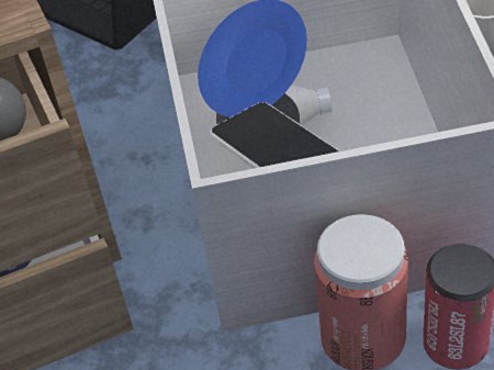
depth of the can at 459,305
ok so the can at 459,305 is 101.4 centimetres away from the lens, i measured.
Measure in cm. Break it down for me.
Distance = 101.4 cm (your figure)
There's nothing to calculate: the depth is 101.4 cm.
